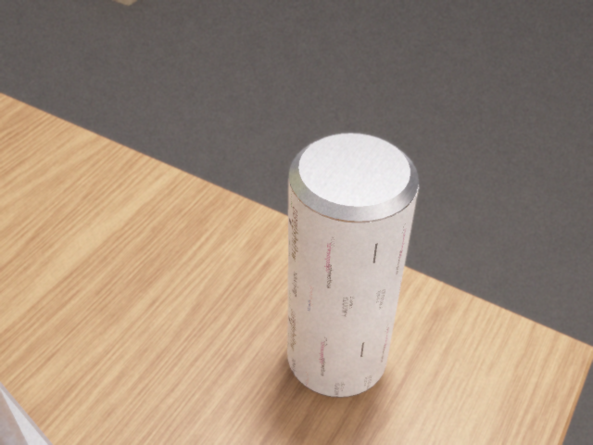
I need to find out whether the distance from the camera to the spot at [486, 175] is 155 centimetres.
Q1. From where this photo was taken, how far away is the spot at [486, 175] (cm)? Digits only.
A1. 156.1

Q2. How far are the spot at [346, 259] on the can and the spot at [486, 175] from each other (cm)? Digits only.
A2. 133.6

